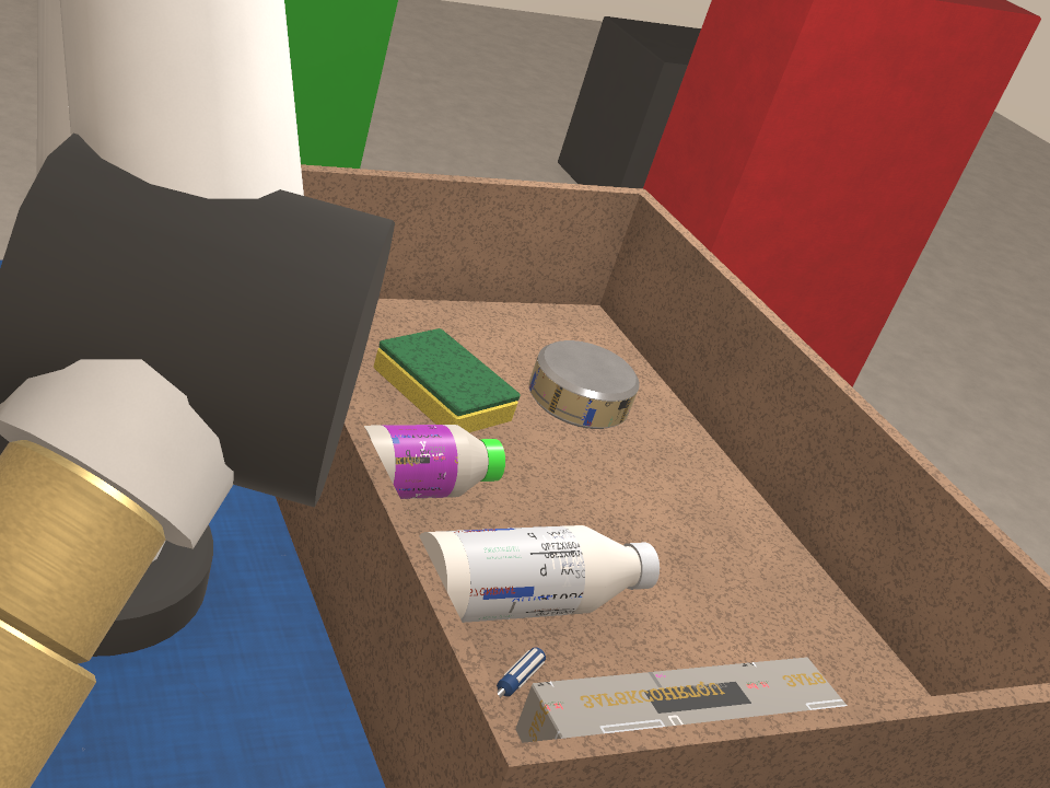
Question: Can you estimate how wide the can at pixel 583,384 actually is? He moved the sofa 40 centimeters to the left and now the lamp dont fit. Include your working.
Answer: Depth: about 98.3 cm
Edges: (534, 368), (633, 401)
Span in the image = sqrt((633 - 534)^2 + (401 - 368)^2) = 104 px
Focal length: about 1240 px
Physical span = depth * span in the image / focal length = 98.3 * 104 / 1240 = 8.2 cm
